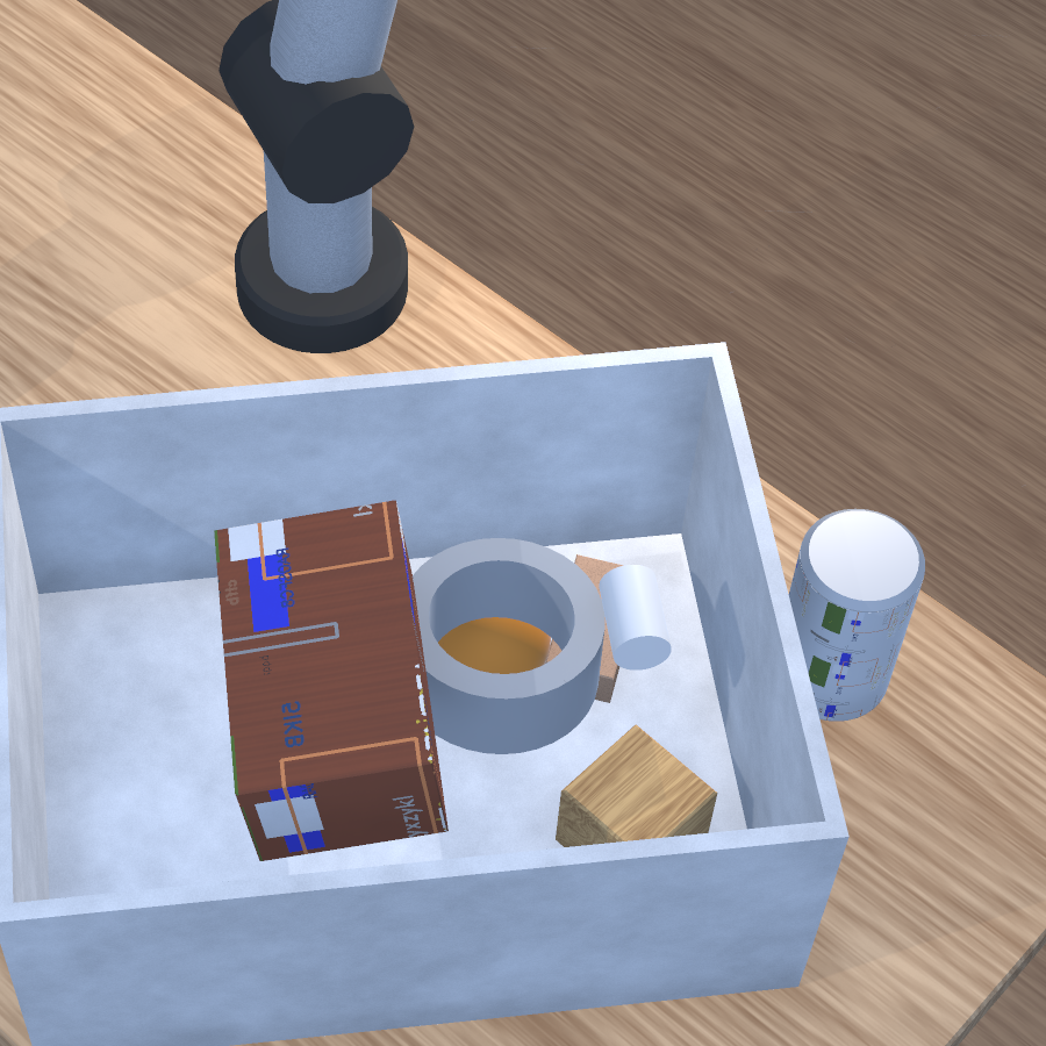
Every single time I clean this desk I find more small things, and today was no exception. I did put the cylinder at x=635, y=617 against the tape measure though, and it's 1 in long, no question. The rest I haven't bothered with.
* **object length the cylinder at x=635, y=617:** 1 in.
